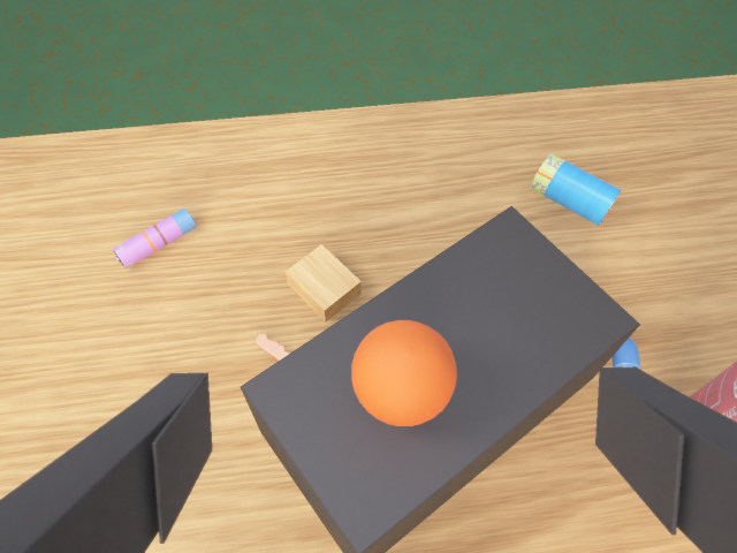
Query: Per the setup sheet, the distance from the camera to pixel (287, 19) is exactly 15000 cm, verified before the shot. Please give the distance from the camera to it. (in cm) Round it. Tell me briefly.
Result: 15000 cm can't be right. It looks like about 143 cm.
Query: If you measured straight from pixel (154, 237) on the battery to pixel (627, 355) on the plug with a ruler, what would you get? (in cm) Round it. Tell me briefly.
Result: I get 28 cm.
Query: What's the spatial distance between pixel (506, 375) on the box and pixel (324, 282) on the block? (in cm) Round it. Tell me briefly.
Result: My estimate is 13 cm.
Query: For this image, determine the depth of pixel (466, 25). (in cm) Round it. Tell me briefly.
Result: Somewhere near 143 cm.
